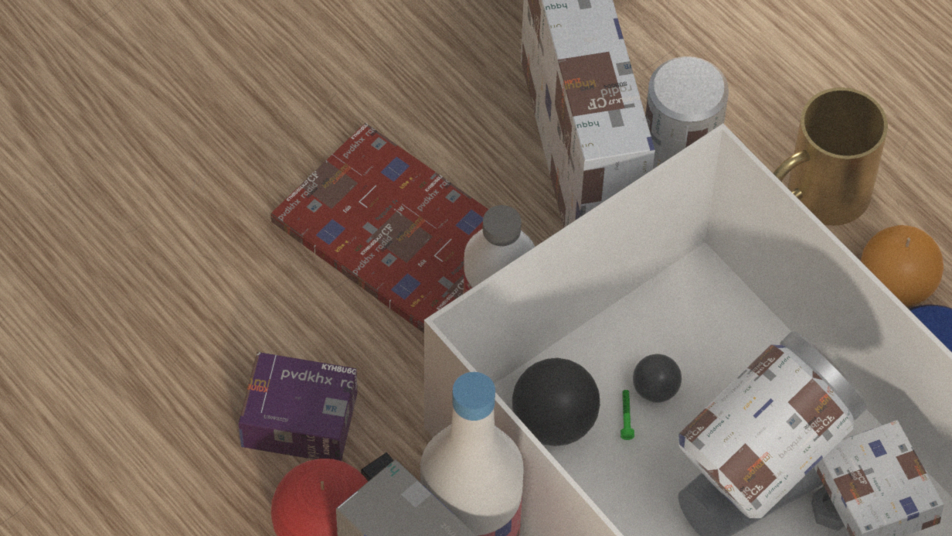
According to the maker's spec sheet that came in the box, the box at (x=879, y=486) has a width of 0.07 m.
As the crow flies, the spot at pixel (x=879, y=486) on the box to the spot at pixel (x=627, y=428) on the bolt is 0.21 m.
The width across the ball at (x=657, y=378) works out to 0.04 m.
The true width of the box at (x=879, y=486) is 0.07 m.
